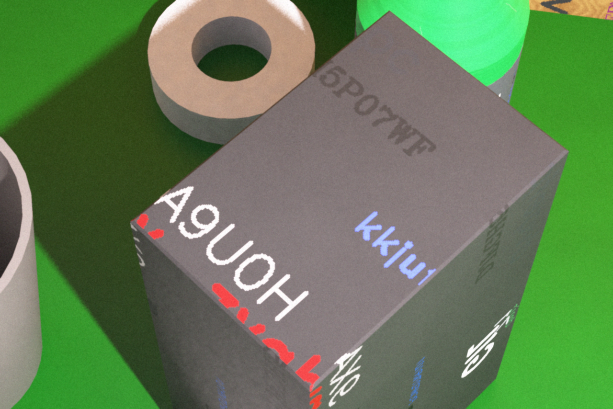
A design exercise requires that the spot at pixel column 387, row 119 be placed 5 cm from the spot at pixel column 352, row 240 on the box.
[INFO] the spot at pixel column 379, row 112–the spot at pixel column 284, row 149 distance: 3 cm
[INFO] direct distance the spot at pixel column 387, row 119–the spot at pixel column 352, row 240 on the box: 4 cm
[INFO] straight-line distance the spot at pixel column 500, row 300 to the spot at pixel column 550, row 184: 6 cm
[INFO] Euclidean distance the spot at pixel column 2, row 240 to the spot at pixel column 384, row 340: 18 cm
